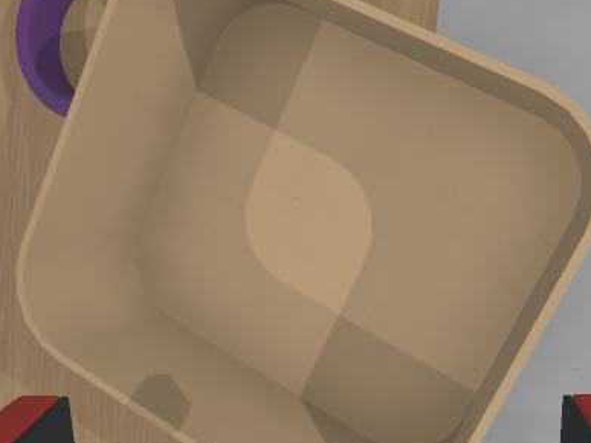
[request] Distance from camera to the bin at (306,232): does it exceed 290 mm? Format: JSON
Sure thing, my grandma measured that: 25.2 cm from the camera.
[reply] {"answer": false}
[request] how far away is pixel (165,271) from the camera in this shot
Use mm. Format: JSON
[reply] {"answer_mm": 278}
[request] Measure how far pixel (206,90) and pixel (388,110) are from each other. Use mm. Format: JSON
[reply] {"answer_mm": 80}
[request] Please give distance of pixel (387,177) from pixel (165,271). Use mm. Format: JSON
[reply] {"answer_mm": 109}
